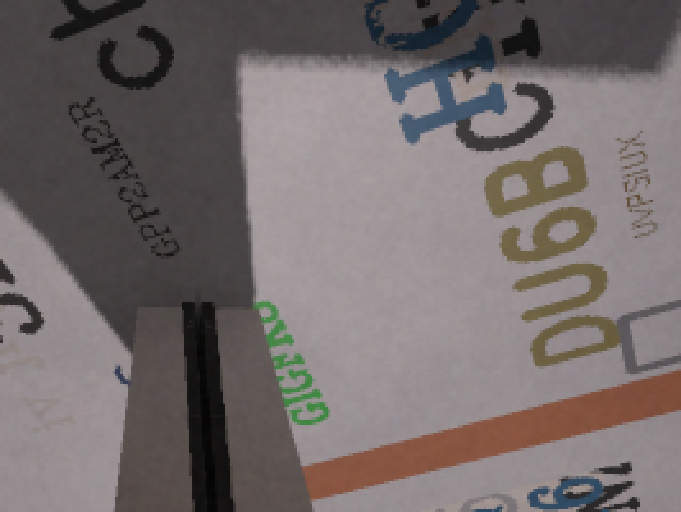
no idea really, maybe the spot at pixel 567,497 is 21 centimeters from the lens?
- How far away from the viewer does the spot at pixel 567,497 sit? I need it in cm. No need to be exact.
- ~17 centimeters
